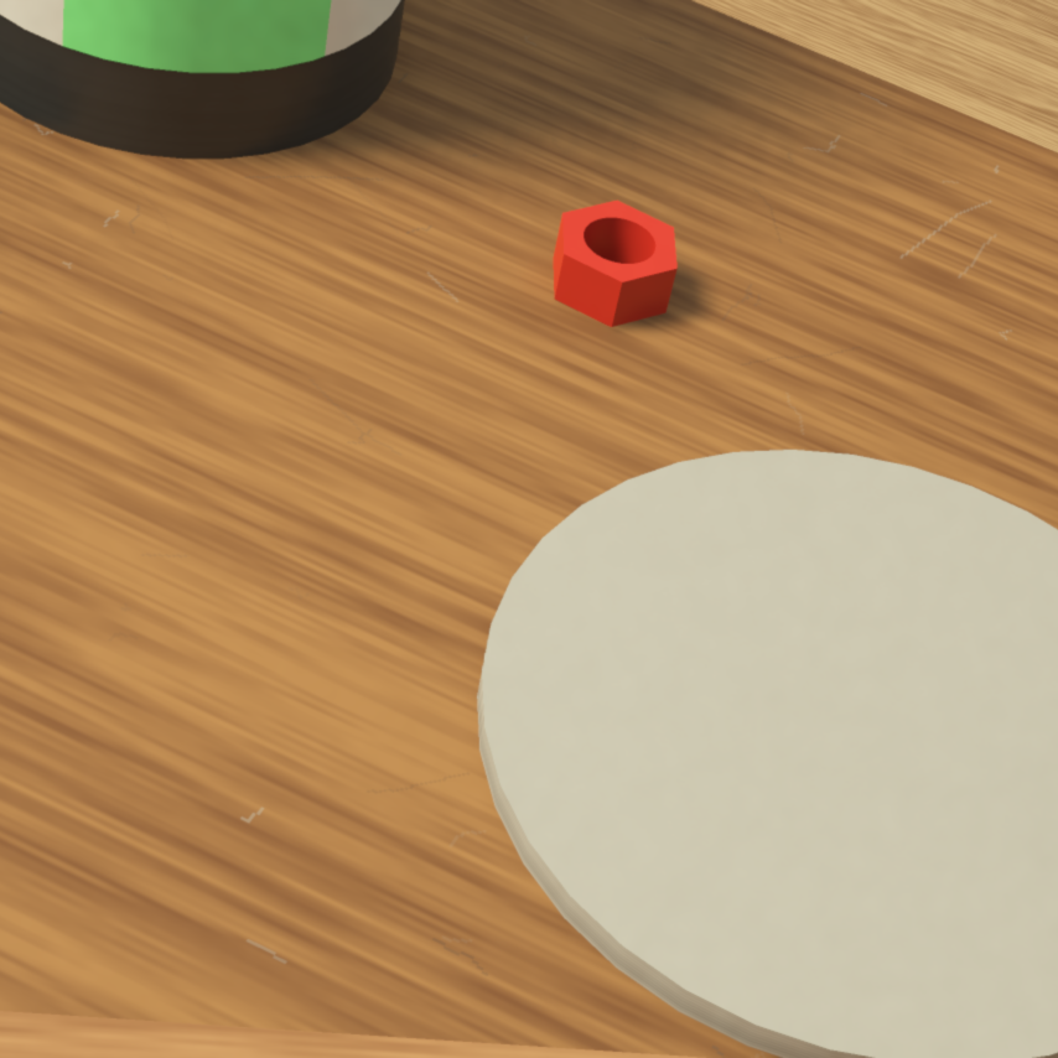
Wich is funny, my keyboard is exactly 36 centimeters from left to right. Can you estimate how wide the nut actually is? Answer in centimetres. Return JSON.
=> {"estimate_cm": 1.7}
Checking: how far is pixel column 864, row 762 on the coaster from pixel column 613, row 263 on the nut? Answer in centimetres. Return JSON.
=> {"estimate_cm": 8.8}
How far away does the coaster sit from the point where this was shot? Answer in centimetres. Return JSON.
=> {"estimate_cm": 28.8}
